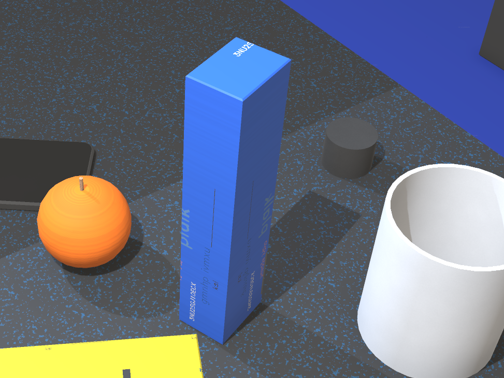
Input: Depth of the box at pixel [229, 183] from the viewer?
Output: Close to 18.4 inches.
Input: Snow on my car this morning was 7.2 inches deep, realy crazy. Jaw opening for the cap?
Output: 1.5 inches wide.
